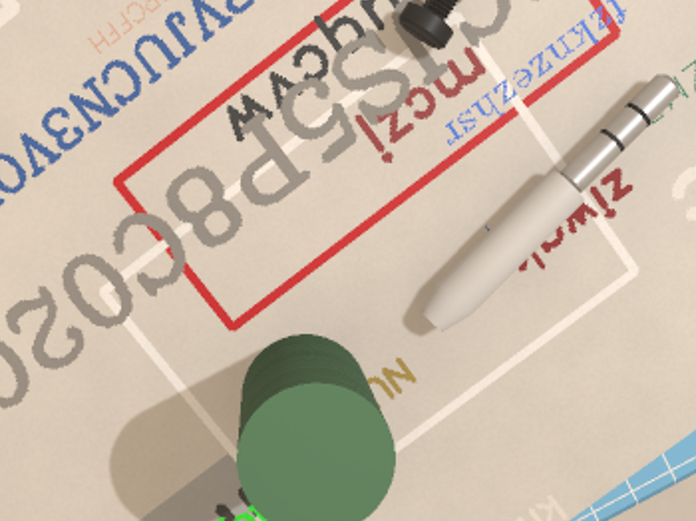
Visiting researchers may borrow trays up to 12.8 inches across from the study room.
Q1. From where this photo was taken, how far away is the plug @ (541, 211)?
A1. 8.3 inches

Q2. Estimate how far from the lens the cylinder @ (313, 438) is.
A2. 6.8 inches

